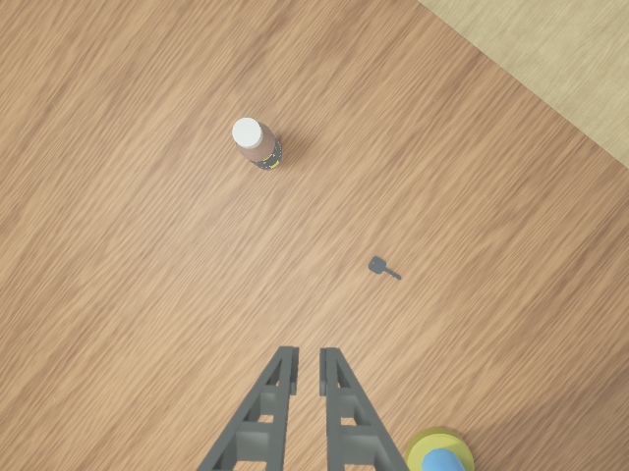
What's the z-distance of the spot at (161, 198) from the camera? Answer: 55.1 cm
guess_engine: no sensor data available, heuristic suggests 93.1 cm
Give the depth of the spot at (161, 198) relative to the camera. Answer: 55.1 cm
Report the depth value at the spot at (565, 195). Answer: 52.7 cm
